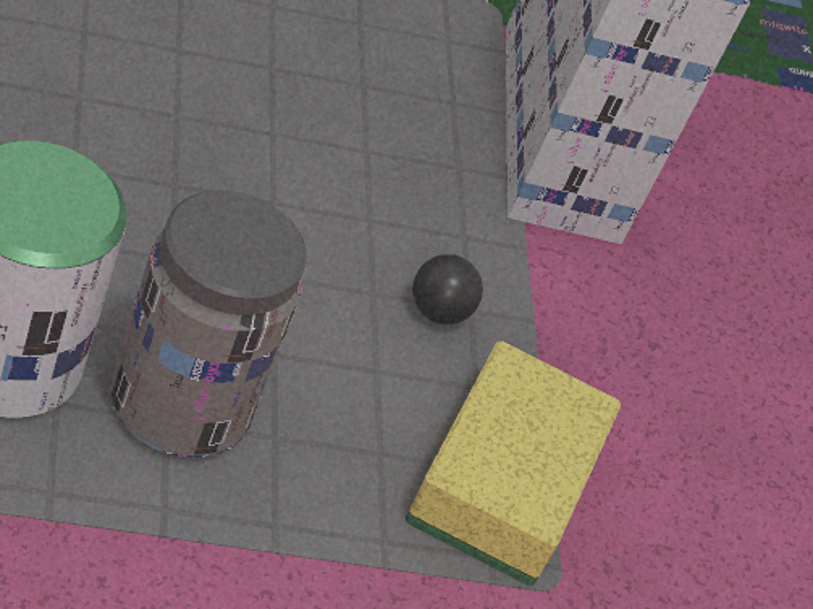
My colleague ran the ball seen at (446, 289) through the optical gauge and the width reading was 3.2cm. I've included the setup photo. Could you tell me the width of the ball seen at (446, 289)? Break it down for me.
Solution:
True size = 3.2 cm (from the question)
Answer: 3.2 cm
